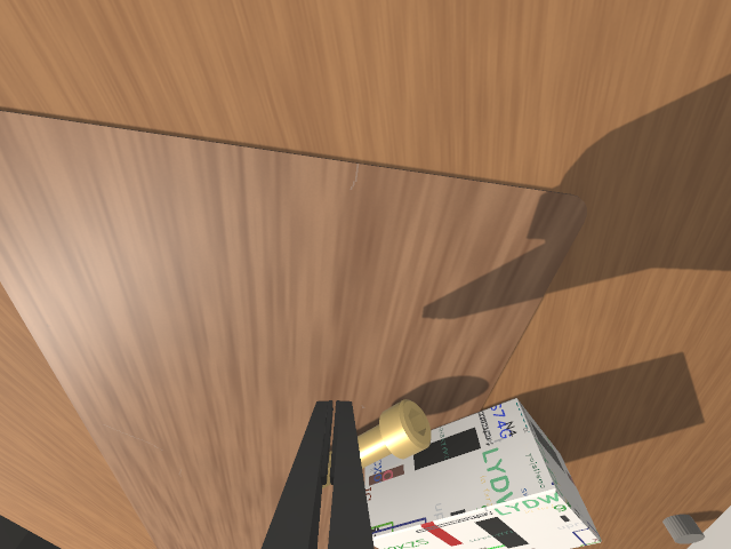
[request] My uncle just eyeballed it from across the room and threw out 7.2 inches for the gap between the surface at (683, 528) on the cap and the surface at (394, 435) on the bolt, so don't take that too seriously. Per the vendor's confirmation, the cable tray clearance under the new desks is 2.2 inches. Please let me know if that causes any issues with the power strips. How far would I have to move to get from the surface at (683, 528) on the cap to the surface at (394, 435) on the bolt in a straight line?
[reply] About 10.3 inches, straight-line.
